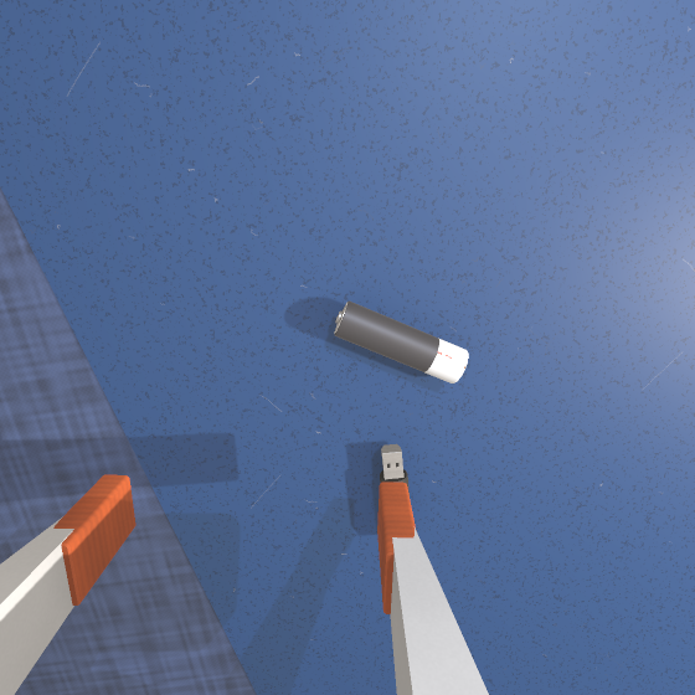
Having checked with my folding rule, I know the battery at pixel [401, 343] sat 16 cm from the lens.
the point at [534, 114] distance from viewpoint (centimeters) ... 15
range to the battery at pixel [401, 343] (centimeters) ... 16
